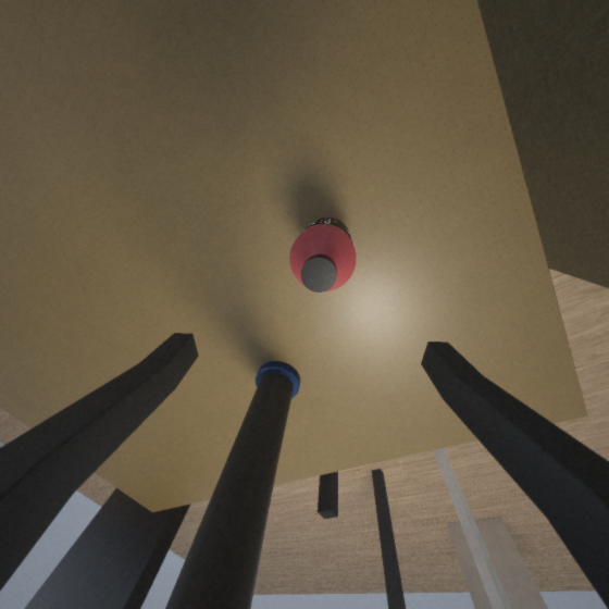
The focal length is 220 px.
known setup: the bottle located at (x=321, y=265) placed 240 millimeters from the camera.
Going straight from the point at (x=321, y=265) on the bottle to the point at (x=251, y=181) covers 274 millimeters.
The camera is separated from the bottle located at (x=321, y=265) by 240 millimeters.
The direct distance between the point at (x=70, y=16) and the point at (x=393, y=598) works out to 3177 millimeters.
